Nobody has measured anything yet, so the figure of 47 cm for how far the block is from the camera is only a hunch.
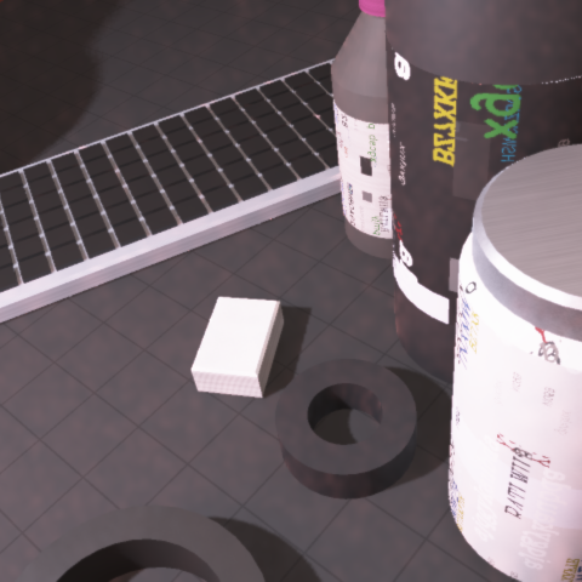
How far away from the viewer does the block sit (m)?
0.36

